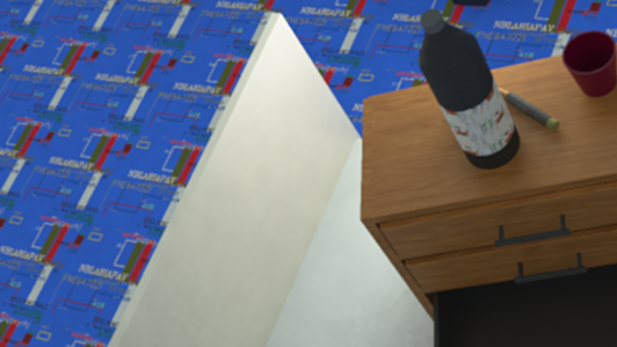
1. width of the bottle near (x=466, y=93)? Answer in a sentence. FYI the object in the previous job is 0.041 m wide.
It's about 0.08 m across.
